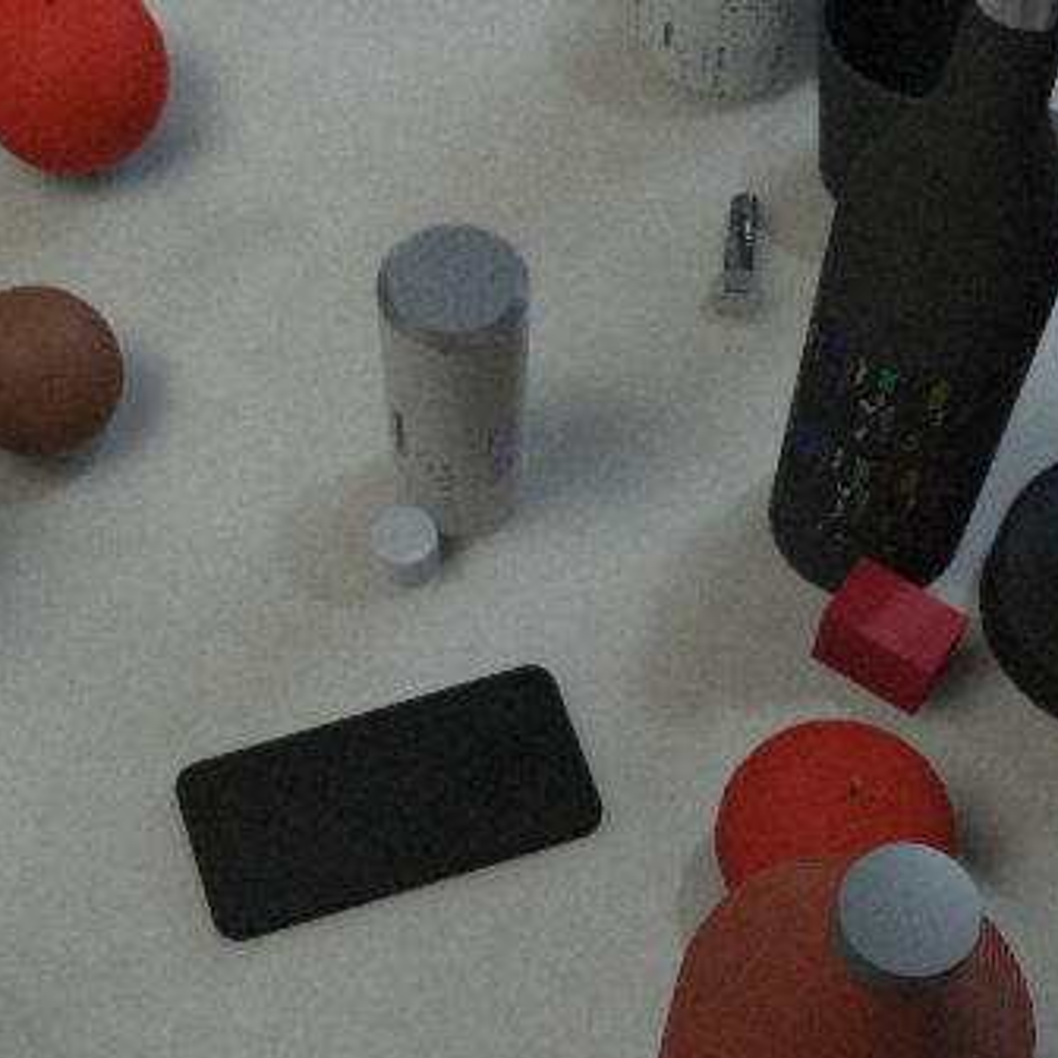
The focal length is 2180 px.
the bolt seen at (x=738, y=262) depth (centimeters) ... 89
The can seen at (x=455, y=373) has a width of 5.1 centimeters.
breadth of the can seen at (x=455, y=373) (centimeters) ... 5.1
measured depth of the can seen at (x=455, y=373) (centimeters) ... 76.3
